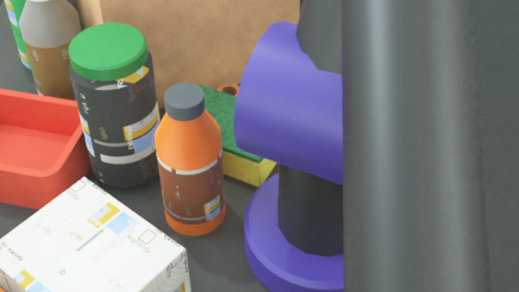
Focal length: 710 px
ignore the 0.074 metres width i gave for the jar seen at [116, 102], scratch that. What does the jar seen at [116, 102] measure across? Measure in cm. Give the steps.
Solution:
Distance ≈ 59.3 cm
Edge pixels: (79, 114), (156, 96)
Apparent size = √((156 − 79)² + (114 − 96)²) = 79 px
Real size = distance × apparent size ÷ focal length = 59.3 × 79 ÷ 710 = 6.6 cm
